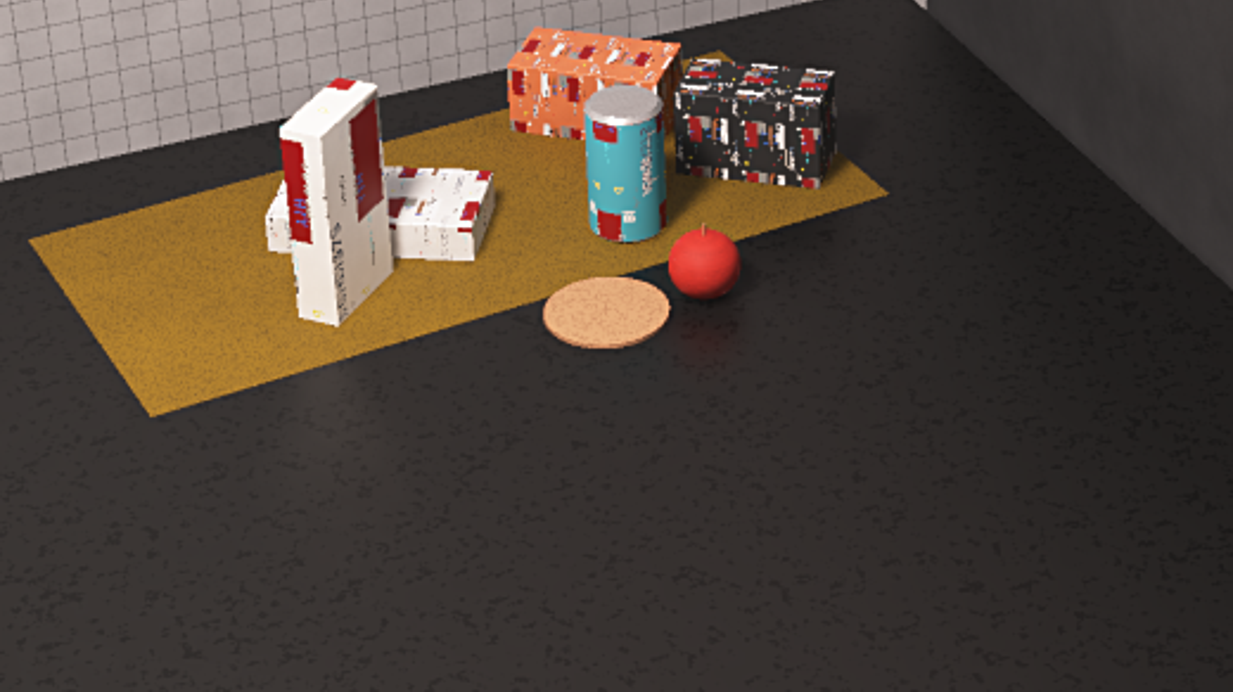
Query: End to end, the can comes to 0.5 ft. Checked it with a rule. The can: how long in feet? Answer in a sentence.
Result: It's 0.5 ft.
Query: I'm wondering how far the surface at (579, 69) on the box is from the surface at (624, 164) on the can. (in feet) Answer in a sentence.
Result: I get 0.7 ft.
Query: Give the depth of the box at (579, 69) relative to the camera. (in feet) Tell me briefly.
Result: 10.8 ft from the camera.
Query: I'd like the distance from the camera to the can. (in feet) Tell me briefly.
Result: 10.2 ft from the camera.
